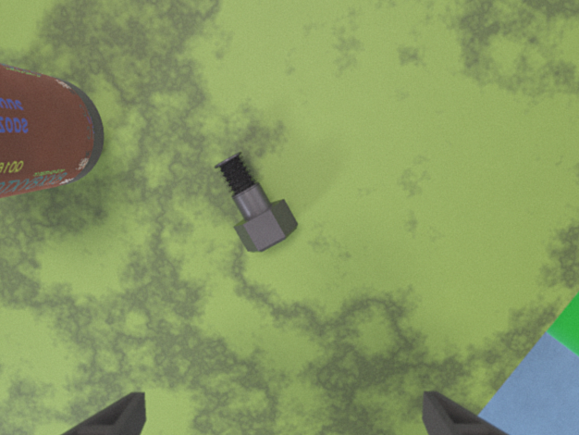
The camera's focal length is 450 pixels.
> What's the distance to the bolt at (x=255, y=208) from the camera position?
Approx. 264 mm.
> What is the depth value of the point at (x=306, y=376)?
Approx. 310 mm.
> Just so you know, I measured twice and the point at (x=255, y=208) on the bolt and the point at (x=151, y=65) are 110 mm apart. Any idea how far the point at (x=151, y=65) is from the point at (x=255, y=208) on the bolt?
110 mm.
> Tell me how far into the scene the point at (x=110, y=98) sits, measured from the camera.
Approx. 279 mm.
